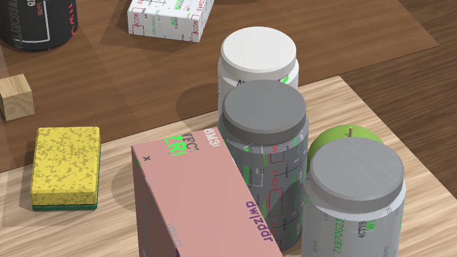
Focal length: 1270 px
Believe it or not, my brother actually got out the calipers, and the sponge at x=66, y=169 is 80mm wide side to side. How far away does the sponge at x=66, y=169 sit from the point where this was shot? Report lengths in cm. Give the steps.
Real size = 8.0 cm, as given
Opposite edges: (32, 168), (99, 168)
Size in pixels = 99 − 32 = 67 px
Depth = focal length × real size / size in pixels = 1270 × 8.0 / 67 = 151.6 cm
